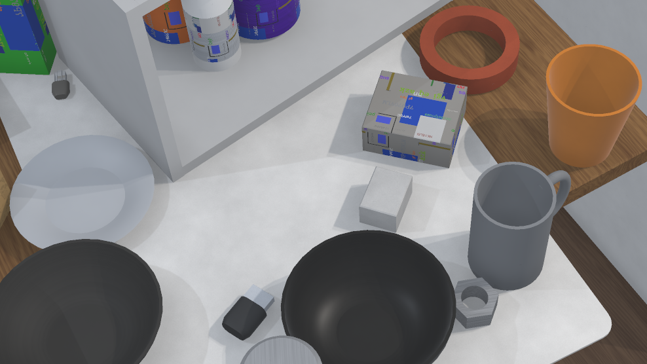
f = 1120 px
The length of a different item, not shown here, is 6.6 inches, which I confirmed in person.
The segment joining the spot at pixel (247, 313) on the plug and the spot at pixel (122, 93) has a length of 9.9 inches.
